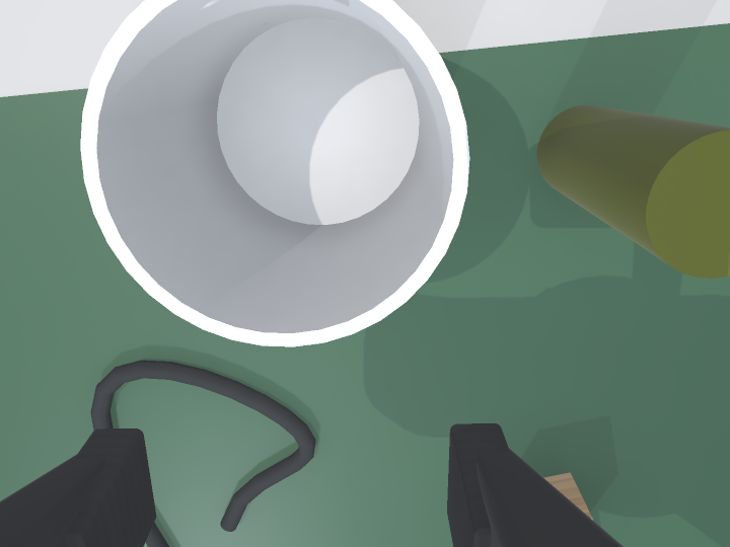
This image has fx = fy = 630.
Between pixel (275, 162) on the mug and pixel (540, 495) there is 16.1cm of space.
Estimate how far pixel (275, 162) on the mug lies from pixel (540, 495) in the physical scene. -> 16.1cm
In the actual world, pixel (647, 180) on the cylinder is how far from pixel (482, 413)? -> 13.7cm
